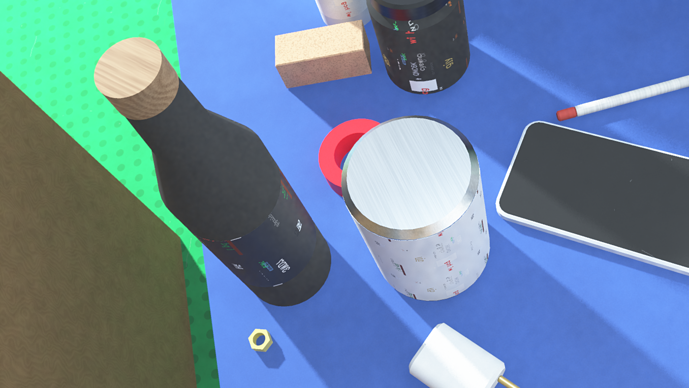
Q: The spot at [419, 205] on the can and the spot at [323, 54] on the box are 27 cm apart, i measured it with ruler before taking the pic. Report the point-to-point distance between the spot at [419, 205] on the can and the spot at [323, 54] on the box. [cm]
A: I get 27 cm.
